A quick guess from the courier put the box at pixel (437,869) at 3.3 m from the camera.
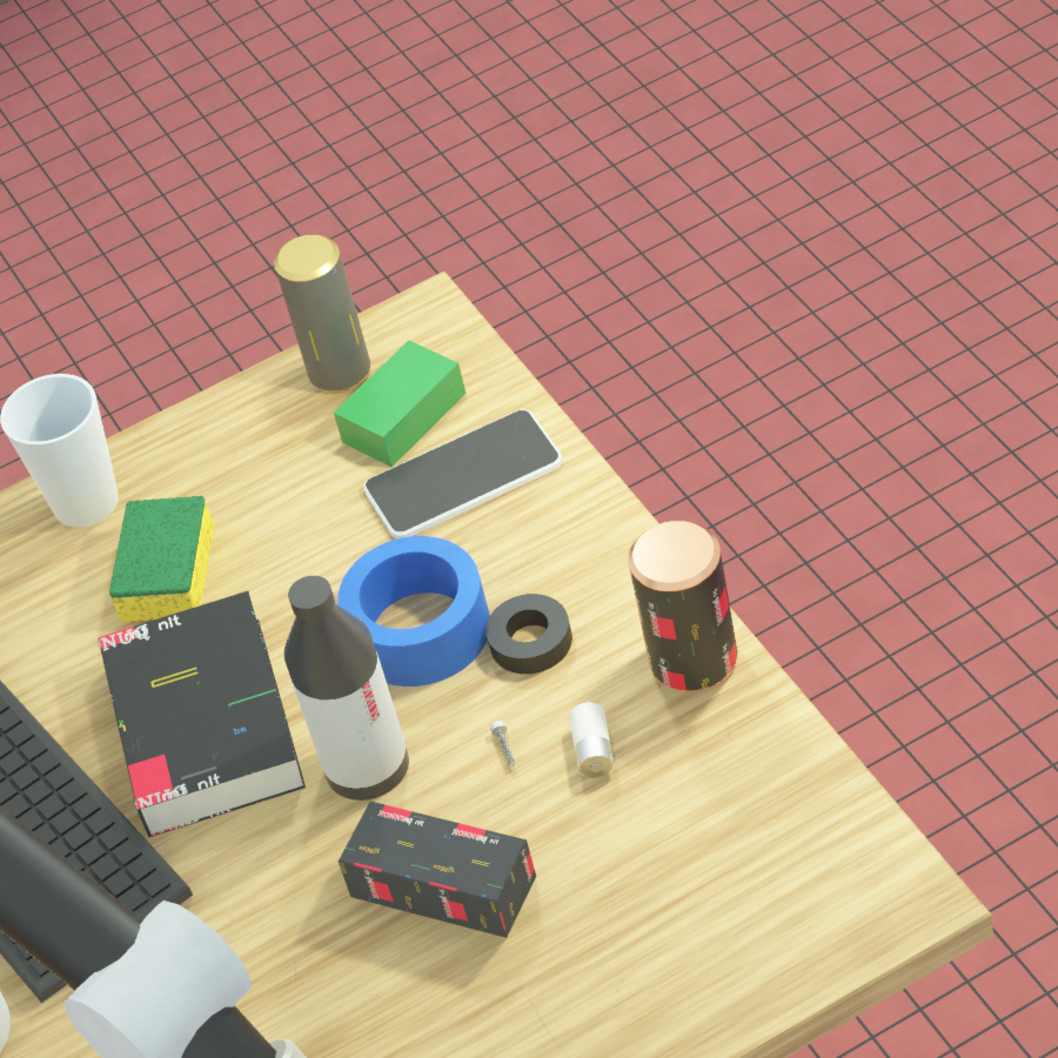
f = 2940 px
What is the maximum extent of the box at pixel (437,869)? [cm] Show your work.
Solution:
Depth ≈ 204.7 cm
Opposite edges: (346, 844), (528, 892)
Size in pixels = √((528 - 346)² + (892 - 844)²) = 188 px
Actual size = depth × size in pixels / focal length = 204.7 × 188 / 2940 = 13.1 cm
